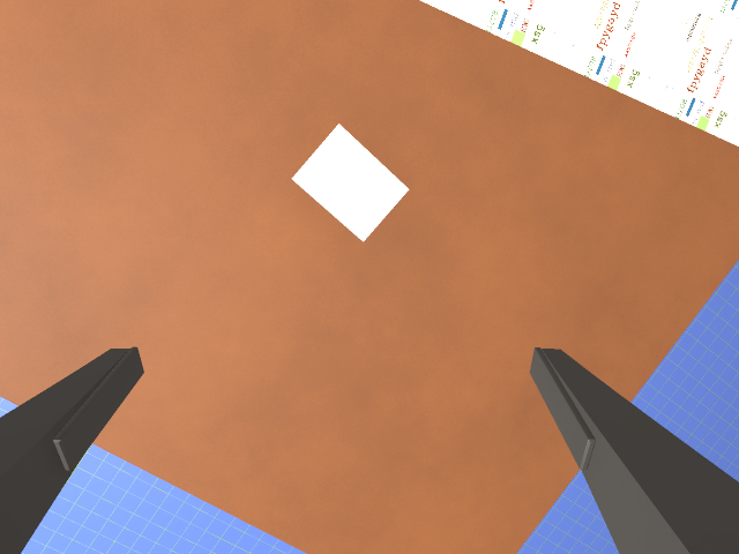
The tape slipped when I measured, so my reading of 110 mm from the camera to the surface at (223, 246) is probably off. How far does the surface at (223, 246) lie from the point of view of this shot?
194 mm
